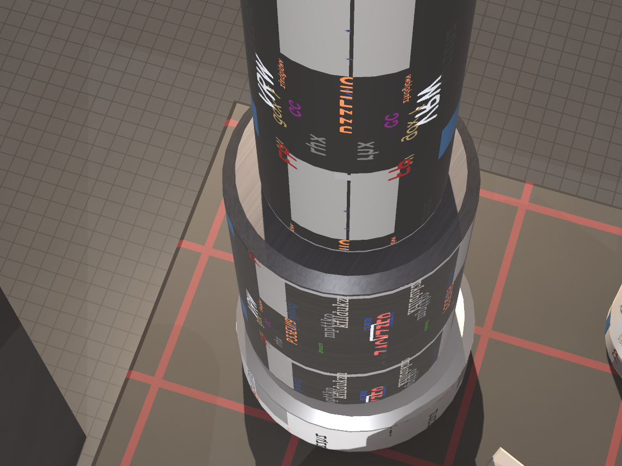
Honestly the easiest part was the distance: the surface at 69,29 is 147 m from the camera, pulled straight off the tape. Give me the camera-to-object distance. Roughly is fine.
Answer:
Roughly 147 centimetres. The 147 m figure must have the wrong number or unit.
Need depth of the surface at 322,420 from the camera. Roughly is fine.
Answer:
49 centimetres
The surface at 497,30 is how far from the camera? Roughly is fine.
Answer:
146 centimetres
